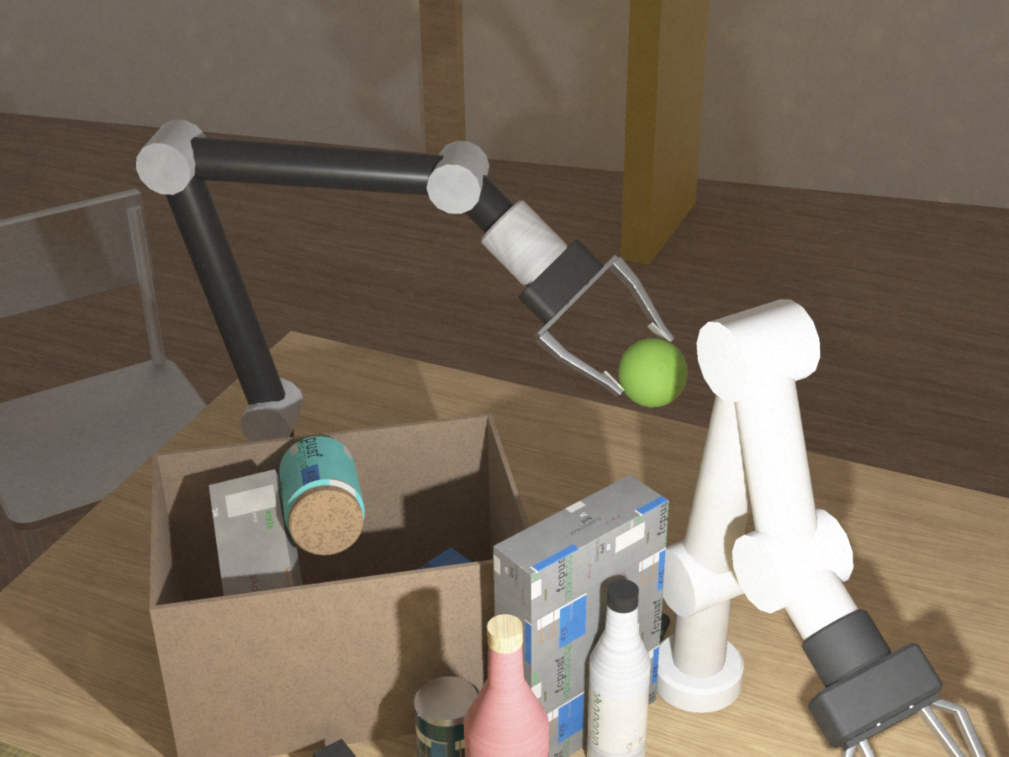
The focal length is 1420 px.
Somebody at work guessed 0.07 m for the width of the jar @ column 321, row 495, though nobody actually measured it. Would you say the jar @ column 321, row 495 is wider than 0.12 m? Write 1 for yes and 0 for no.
0
